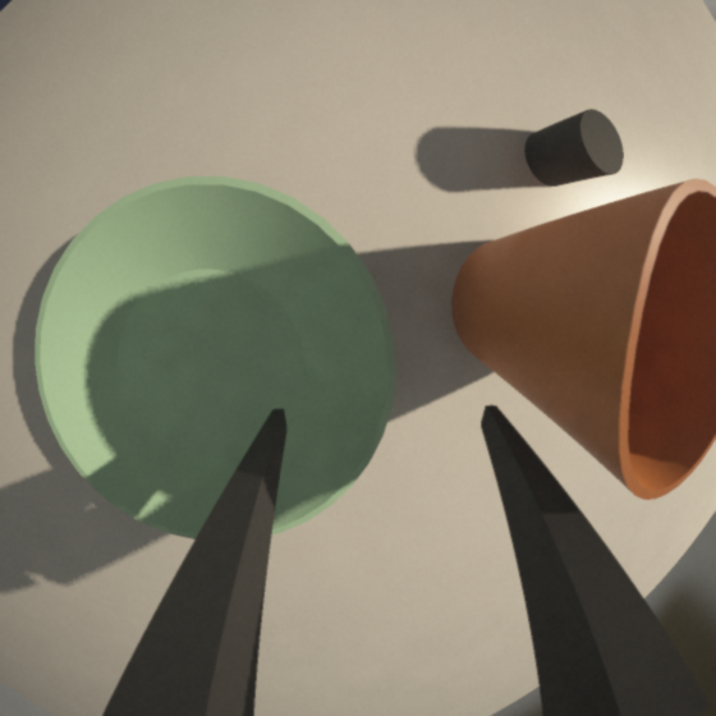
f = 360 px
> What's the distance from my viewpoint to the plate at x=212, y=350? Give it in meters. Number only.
0.133
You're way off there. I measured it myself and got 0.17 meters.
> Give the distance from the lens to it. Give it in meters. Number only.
0.17
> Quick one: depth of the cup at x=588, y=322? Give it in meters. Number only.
0.082
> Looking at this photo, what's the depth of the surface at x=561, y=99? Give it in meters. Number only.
0.178
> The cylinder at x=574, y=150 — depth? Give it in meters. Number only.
0.144
